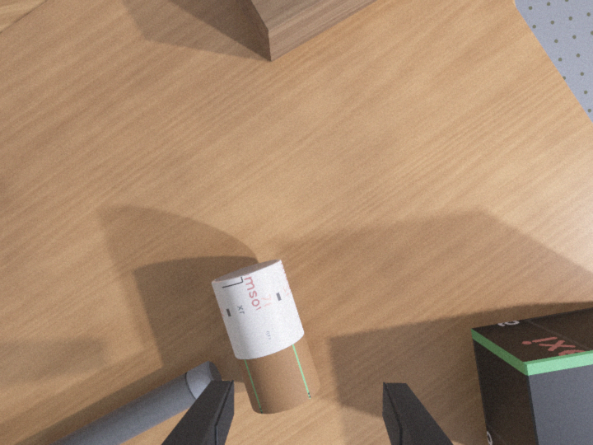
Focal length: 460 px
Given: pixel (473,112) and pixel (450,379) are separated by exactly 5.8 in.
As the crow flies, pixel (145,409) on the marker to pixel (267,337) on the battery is 3.1 in.
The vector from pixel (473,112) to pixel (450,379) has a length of 5.8 in.
